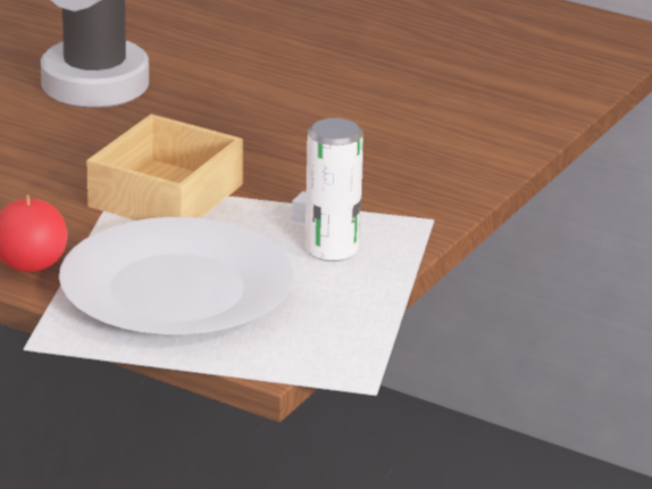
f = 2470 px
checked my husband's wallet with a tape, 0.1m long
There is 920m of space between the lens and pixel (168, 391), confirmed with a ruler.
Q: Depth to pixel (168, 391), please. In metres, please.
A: Roughly 3.36m. The 920m figure must have the wrong number or unit.
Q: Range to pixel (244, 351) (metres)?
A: 2.27m.
